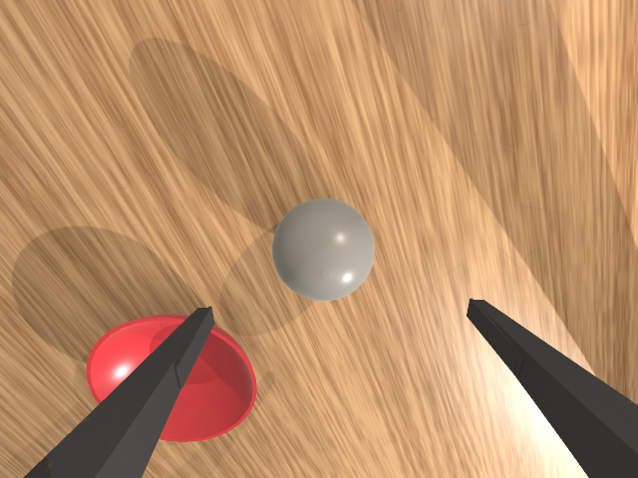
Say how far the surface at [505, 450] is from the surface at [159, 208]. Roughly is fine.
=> Straight line: 43 cm.
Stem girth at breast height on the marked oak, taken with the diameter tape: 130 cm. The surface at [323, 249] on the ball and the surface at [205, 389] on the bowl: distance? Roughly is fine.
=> I get 20 cm.
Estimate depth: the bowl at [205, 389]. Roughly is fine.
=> It's 27 cm away.
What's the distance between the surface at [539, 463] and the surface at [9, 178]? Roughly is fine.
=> It comes to 57 cm.
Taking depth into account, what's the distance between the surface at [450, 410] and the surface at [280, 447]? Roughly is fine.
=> Straight line: 18 cm.
